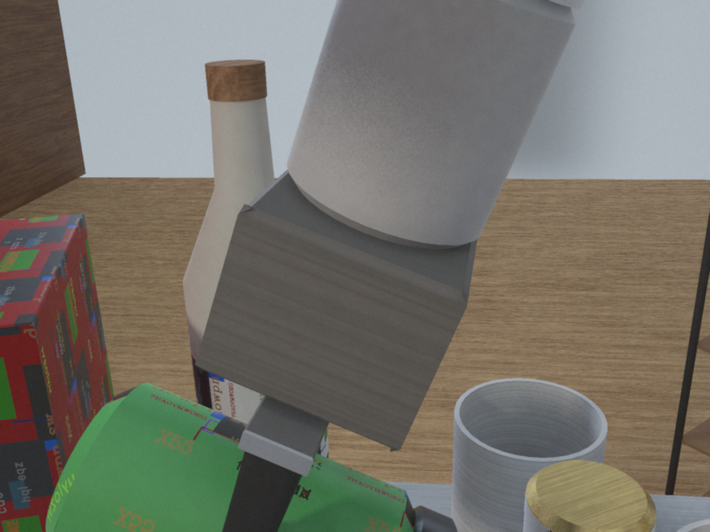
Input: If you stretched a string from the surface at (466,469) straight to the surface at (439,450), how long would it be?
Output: 1715 millimetres
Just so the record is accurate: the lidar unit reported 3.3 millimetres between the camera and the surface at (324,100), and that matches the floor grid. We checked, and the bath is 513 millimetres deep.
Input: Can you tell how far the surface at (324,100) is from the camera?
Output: 3.3 millimetres can't be right. It looks like about 168 millimetres.
